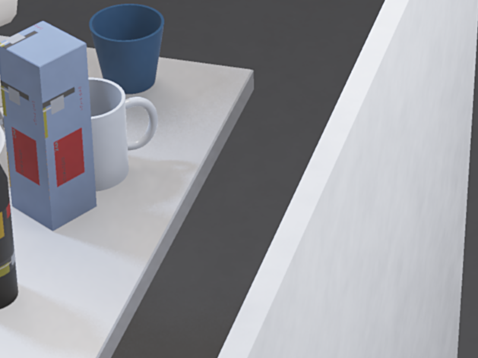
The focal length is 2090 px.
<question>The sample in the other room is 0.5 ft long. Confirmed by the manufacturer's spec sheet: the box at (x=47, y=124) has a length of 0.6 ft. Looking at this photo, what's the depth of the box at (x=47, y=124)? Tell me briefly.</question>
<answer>It's 5.8 ft away.</answer>
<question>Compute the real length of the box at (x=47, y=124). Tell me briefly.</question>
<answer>0.6 ft.</answer>
